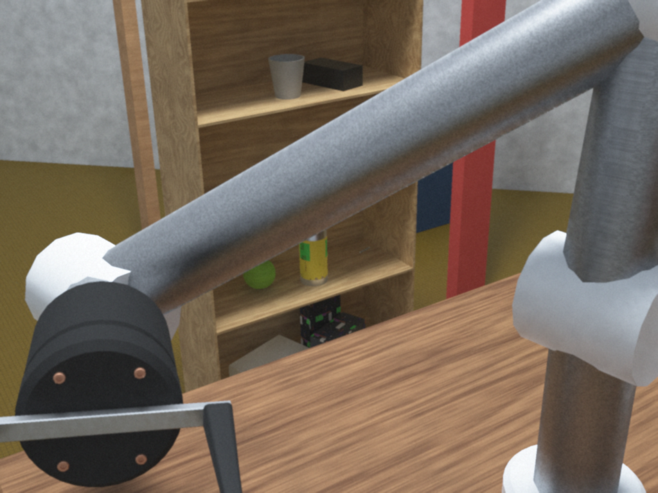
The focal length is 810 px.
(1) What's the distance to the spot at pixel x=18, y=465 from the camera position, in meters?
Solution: 0.594m.
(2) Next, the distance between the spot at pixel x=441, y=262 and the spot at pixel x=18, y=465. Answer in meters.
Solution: 2.319m.
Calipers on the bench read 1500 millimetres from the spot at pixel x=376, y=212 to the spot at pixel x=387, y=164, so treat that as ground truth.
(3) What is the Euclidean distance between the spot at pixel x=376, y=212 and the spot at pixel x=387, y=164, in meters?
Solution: 1.5m.
